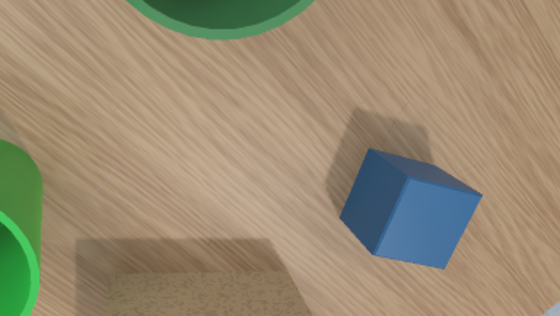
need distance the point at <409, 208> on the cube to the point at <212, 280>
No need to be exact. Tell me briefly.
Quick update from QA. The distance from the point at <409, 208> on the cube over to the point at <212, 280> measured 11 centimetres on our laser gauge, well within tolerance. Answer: 11 centimetres, going by the figure you gave.
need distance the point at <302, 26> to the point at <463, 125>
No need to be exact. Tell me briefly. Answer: 11 centimetres
